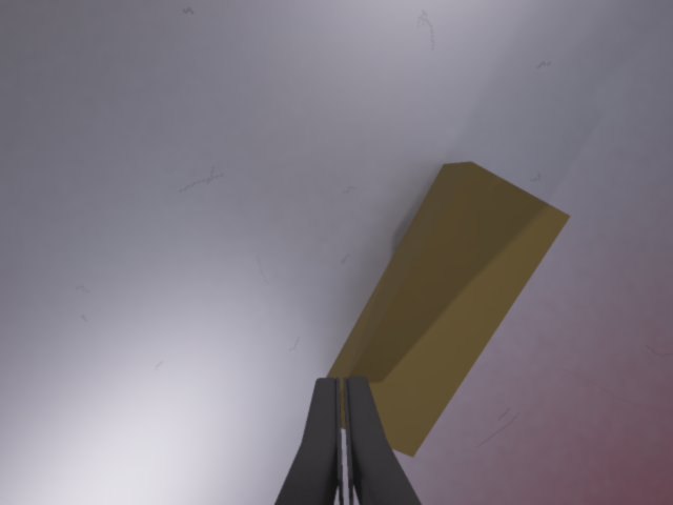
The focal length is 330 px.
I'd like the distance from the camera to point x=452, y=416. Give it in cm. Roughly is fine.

12 cm

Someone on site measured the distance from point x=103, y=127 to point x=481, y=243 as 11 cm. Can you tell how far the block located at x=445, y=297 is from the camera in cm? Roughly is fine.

9 cm

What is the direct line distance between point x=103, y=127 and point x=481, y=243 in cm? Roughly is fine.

11 cm

